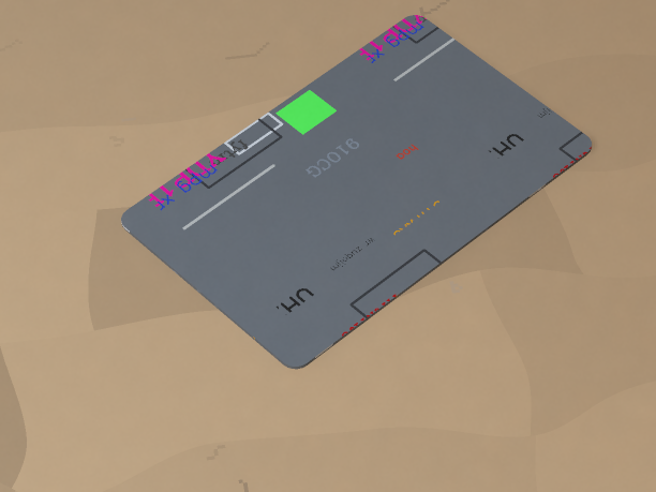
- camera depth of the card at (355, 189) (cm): 53.7
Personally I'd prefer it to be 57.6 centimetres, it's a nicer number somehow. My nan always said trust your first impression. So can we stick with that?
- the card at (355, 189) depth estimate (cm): 53.7
